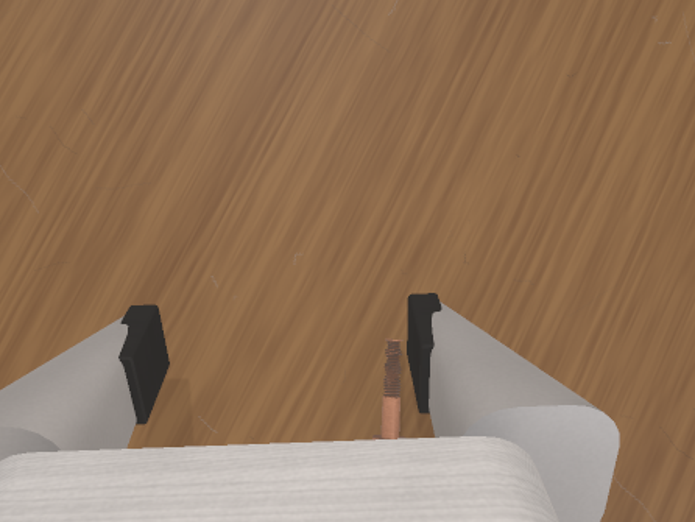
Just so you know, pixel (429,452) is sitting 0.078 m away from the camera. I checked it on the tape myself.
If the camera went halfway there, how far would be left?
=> 0.039 m.
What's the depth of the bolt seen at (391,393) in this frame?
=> 0.14 m.
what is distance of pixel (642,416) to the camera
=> 0.146 m.
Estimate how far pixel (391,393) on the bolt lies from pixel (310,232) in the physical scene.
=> 0.044 m.
